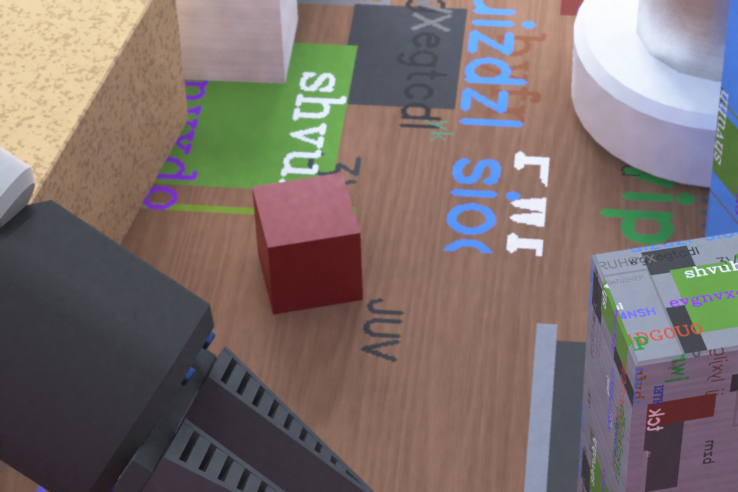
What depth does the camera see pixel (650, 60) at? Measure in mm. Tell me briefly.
806mm from the camera.
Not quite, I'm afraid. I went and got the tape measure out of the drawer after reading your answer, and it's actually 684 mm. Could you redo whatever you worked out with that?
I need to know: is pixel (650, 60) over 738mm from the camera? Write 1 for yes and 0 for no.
0
